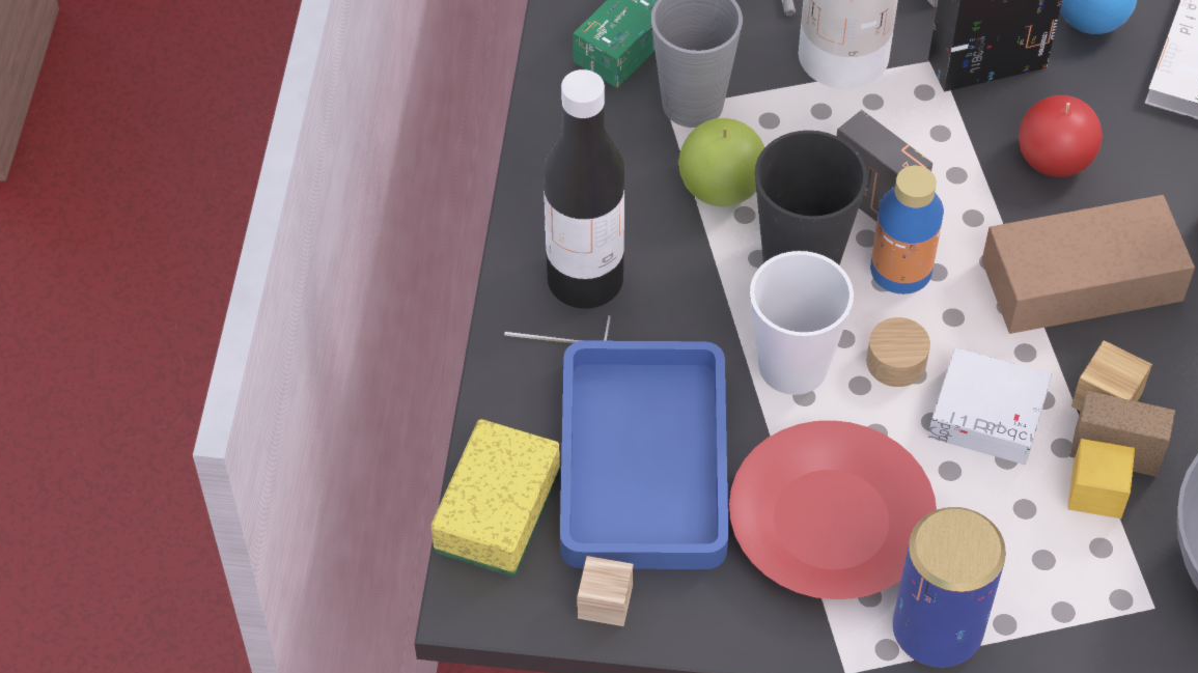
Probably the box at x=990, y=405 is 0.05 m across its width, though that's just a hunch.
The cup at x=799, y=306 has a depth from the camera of 1.88 m.
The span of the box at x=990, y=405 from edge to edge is 0.07 m.
